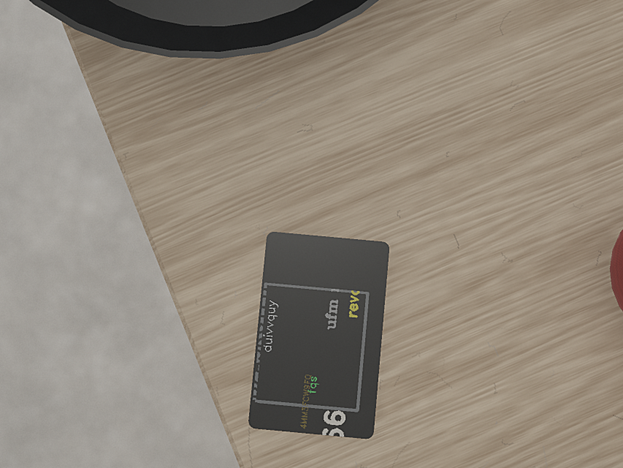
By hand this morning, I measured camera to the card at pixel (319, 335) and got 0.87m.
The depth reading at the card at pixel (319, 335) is 0.87m.
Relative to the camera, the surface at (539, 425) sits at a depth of 0.862m.
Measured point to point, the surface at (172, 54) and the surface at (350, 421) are 0.216m apart.
